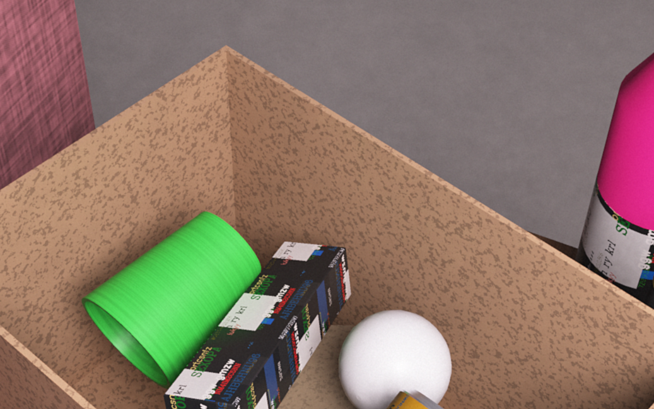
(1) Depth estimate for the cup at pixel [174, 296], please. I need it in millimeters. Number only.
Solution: 738
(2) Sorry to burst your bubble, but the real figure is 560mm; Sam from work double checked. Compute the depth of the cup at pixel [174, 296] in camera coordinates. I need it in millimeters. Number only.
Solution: 560
